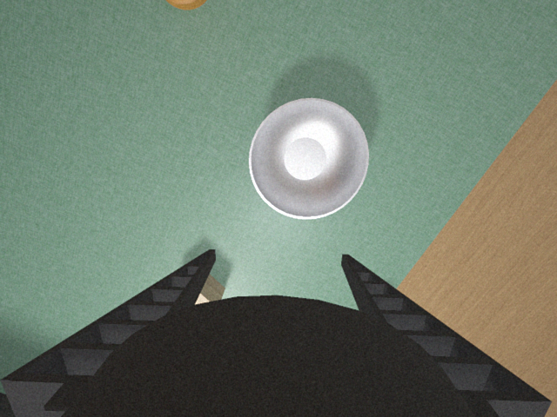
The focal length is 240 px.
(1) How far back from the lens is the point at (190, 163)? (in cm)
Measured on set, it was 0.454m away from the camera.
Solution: 45.4cm
